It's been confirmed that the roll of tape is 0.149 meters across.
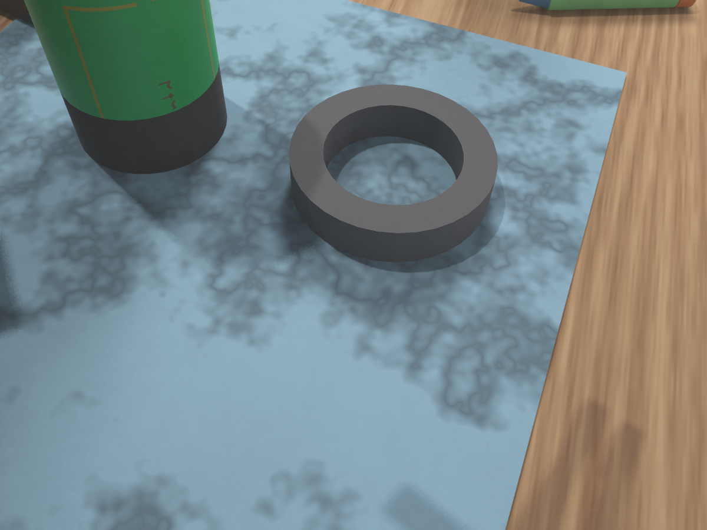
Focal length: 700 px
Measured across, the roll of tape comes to 0.149 meters.
